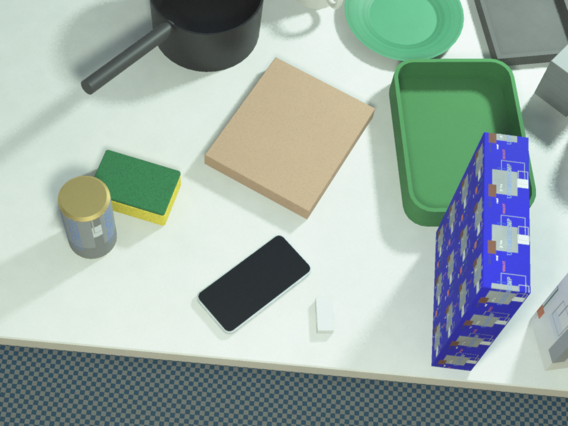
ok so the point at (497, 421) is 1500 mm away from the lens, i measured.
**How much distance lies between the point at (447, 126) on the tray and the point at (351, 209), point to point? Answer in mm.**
Going straight from the point at (447, 126) on the tray to the point at (351, 209) covers 158 mm.

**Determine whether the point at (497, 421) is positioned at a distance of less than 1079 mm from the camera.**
No.

